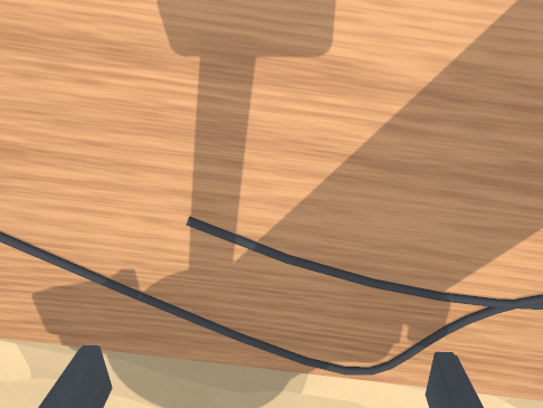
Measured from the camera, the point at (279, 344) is 197 mm away.
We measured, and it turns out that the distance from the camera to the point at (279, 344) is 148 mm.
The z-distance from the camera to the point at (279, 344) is 148 mm.
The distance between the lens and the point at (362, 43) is 94 mm.
